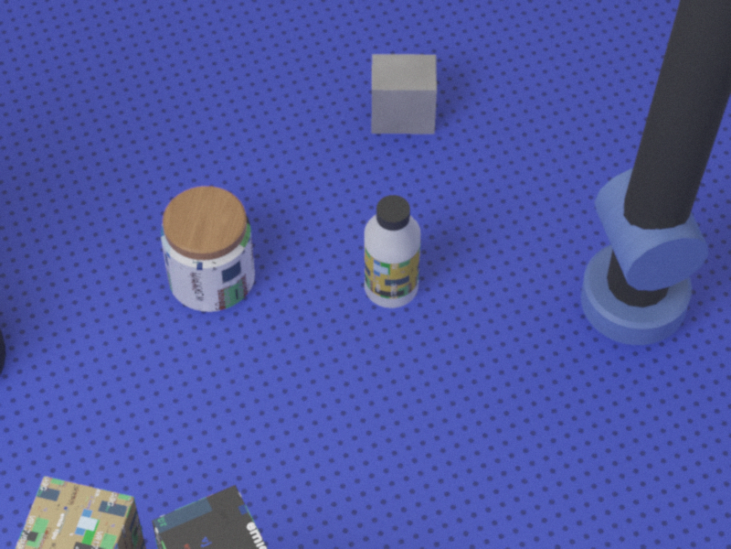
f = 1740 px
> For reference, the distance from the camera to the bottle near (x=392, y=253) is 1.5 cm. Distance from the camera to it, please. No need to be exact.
1.5 cm can't be right. It looks like about 1.5m.
